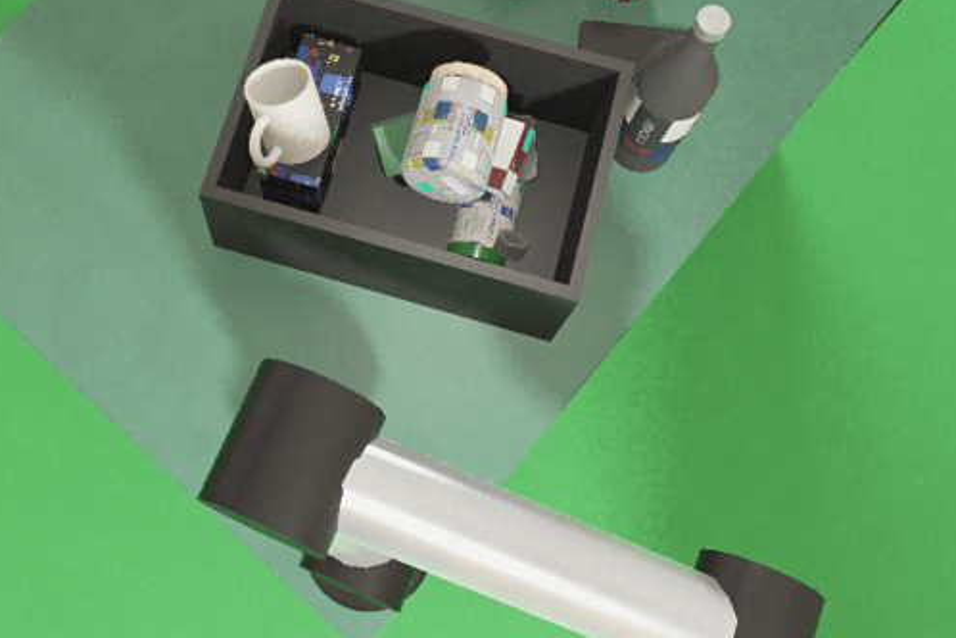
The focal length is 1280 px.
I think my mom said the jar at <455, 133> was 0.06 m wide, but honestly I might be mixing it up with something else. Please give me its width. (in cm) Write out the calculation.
Depth ≈ 124.8 cm
Edges: (415, 121), (497, 144)
Size in the image = √((497 − 415)² + (144 − 121)²) = 85 px
Real size = depth × size in the image ÷ focal length = 124.8 × 85 ÷ 1280 = 8.3 cm
